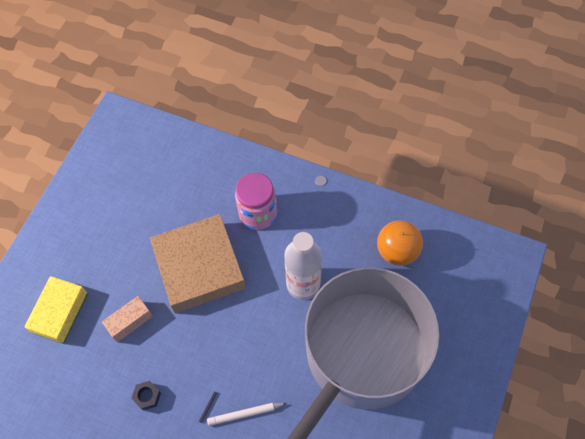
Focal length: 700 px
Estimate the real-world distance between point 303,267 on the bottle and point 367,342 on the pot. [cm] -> about 19.1 cm
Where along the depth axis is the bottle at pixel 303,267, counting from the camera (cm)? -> about 105.9 cm
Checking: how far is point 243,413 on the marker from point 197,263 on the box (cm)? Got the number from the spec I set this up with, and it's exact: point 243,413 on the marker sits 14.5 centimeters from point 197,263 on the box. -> 14.5 cm
